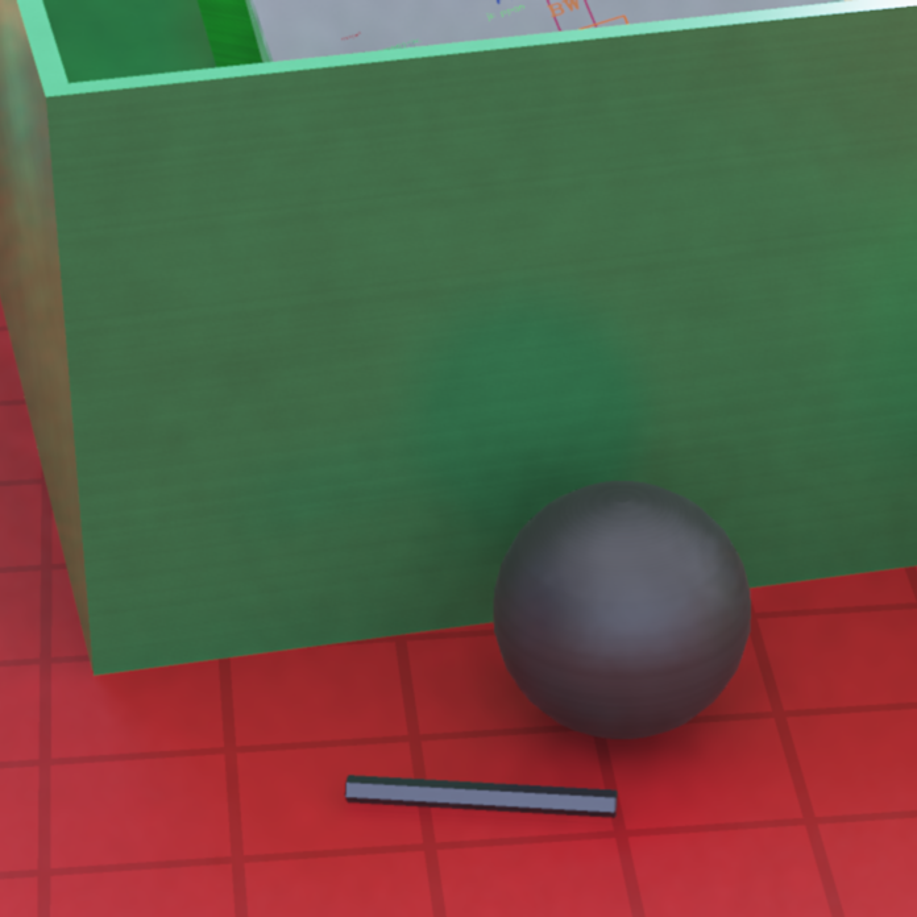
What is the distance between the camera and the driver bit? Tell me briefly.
938mm, roughly.
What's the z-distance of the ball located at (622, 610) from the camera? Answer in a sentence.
That's 924mm.
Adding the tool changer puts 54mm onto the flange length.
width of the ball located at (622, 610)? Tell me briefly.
Close to 65mm.
